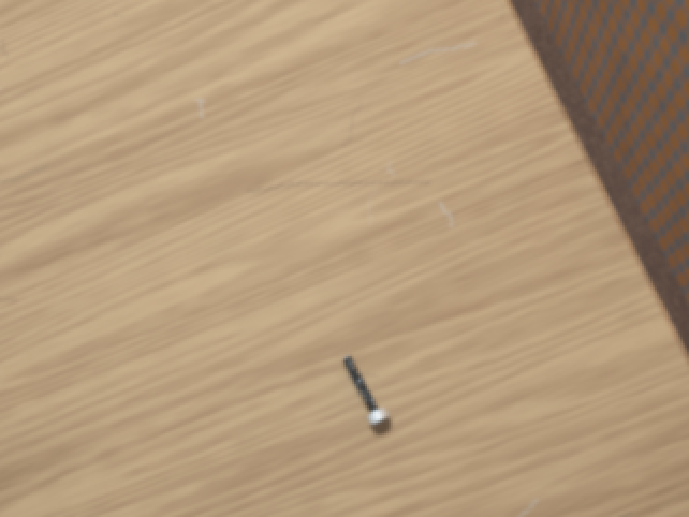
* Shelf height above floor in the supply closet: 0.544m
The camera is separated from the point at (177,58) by 0.245m.
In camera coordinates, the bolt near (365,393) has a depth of 0.21m.
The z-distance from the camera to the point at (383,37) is 0.241m.
